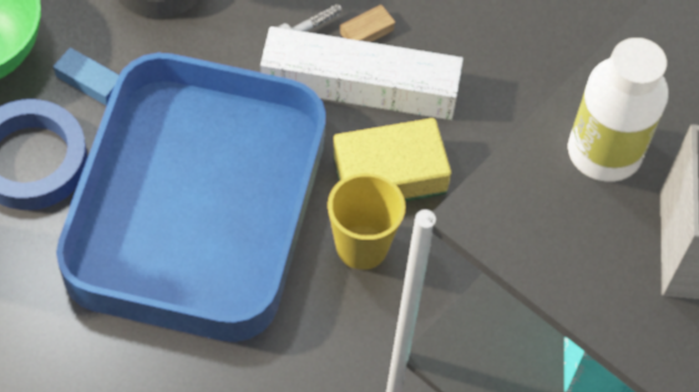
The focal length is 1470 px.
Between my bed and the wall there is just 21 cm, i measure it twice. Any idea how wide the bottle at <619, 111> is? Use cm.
4.5 cm.
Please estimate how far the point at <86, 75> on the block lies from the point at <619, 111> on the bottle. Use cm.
69.9 cm.
